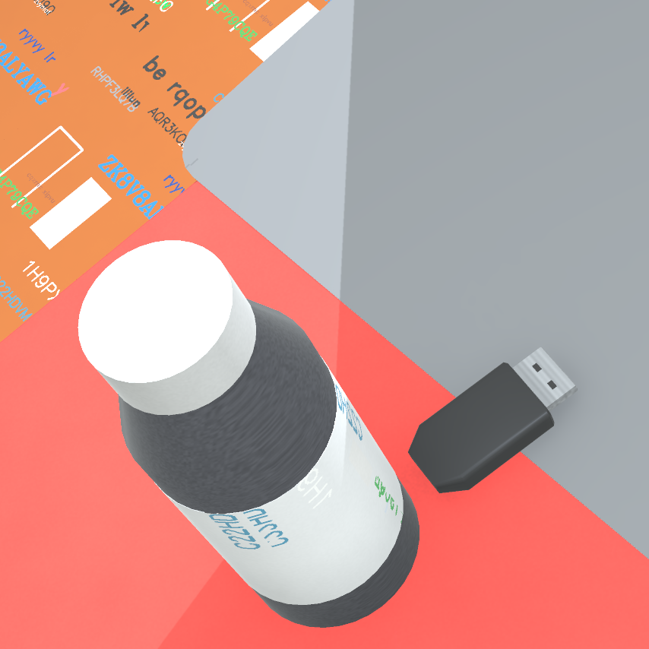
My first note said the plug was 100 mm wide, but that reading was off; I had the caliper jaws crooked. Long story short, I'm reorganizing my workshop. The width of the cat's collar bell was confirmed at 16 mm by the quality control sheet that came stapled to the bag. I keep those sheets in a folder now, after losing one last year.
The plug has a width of 20 mm.
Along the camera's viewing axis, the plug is 420 mm out.
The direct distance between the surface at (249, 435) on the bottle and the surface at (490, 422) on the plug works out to 92 mm.
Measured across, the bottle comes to 41 mm.
